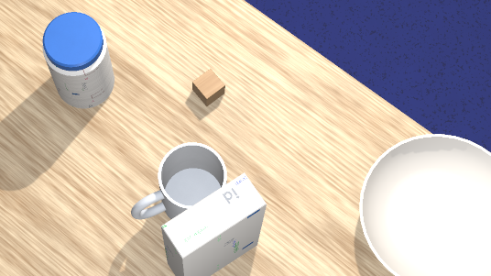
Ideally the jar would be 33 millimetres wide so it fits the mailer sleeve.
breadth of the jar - 64 millimetres
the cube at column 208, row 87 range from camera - 1153 millimetres
